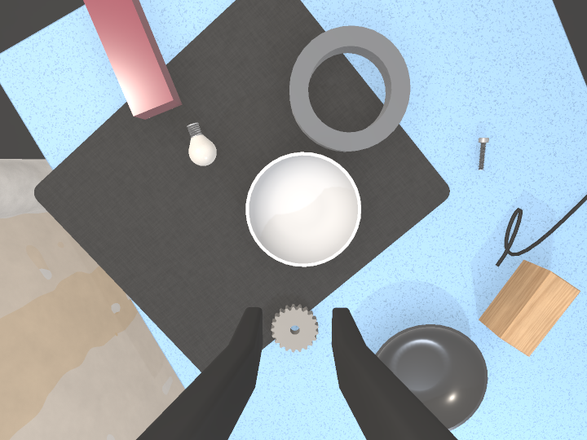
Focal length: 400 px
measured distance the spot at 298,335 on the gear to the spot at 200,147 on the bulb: 8 inches
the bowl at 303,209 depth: 16 inches
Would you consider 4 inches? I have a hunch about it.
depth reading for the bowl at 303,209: 16 inches
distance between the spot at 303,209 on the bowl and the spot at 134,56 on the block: 8 inches
